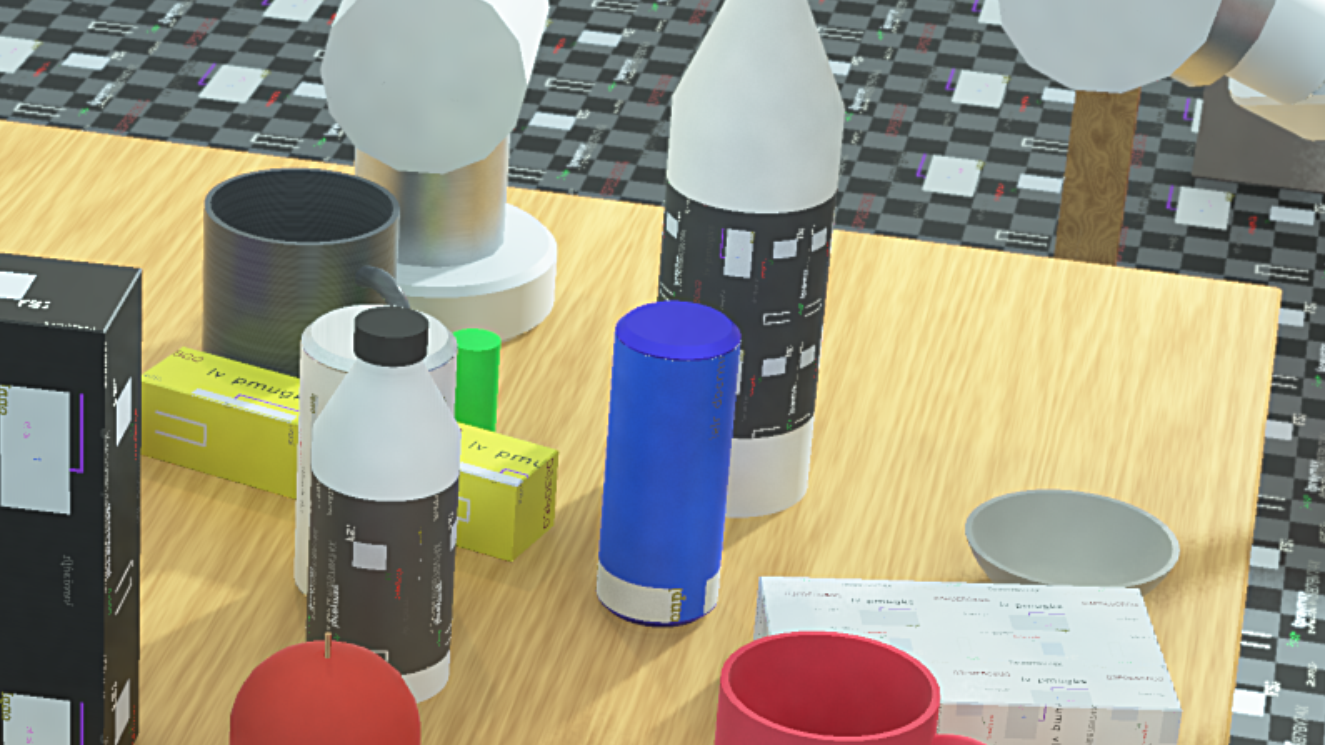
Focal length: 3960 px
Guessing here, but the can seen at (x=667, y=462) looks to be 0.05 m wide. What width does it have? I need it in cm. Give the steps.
Distance from the camera ≈ 167.9 cm
Endpoints: (605, 459), (728, 469)
Size in pixels = sqrt((728 - 605)^2 + (469 - 459)^2) = 123 px
True size = distance from the camera * size in pixels / focal length = 167.9 * 123 / 3960 = 5.2 cm
